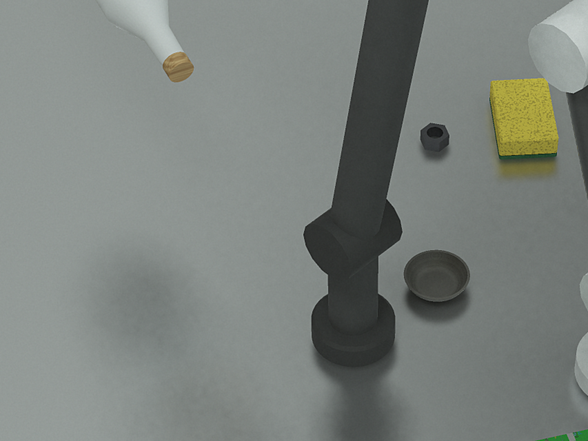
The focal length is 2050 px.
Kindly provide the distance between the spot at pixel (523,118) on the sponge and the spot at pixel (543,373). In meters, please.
~0.38 meters
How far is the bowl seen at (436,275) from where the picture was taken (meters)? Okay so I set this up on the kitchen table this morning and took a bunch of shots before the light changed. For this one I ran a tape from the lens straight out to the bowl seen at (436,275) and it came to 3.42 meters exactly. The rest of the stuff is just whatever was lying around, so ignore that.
3.42 meters
